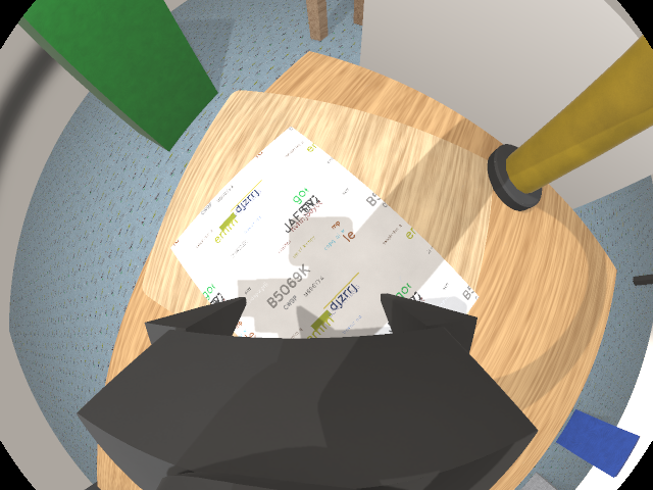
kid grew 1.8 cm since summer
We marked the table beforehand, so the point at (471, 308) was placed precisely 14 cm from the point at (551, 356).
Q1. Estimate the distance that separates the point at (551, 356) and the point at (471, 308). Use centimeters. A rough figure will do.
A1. 14

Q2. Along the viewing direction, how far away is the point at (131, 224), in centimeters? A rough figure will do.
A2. 97

